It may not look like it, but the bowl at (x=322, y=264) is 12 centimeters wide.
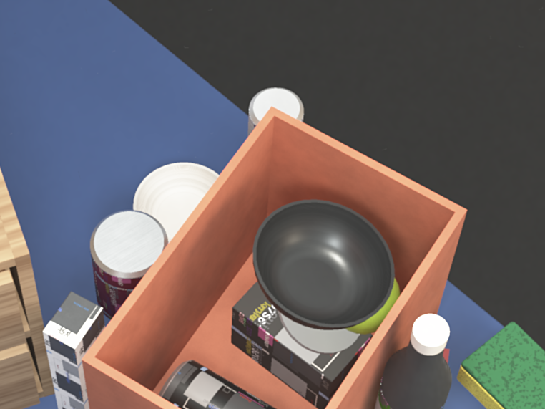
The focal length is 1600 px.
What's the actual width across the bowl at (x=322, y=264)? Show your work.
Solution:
Actual size = 12.0 cm (given)
Answer: 12.0 cm
